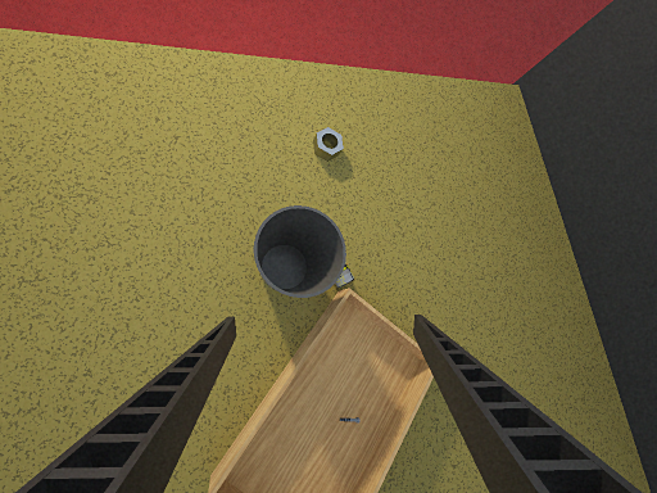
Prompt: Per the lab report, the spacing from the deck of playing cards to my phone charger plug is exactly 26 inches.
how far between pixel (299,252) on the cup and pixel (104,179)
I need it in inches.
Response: ~9.6 inches

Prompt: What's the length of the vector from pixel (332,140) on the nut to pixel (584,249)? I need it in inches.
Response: ~19.9 inches

